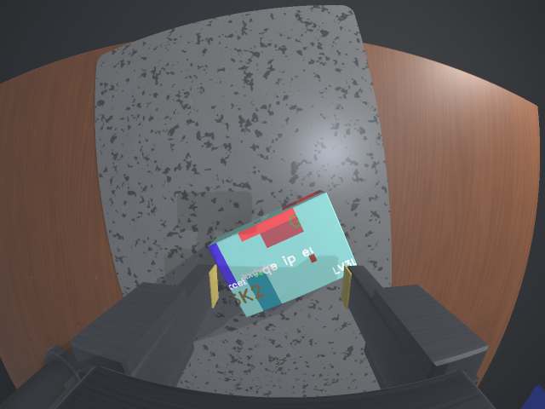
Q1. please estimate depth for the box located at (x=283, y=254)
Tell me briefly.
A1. About 197 mm.

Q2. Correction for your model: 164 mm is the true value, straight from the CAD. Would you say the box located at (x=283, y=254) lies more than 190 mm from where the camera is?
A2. no

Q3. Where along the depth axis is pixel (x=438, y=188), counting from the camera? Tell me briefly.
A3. The depth is 186 mm.

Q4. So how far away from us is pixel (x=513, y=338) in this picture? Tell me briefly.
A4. 822 mm from the camera.

